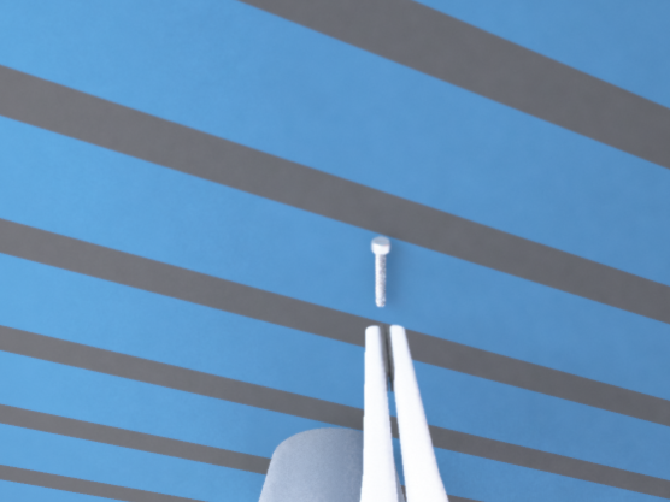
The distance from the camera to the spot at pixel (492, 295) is 17 centimeters.
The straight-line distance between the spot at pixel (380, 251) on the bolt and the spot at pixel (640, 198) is 8 centimeters.
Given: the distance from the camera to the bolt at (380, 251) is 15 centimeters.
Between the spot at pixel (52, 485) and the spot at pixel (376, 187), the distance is 22 centimeters.
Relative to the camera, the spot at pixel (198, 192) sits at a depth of 15 centimeters.
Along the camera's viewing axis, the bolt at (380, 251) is 15 centimeters out.
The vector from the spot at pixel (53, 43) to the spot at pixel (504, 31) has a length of 11 centimeters.
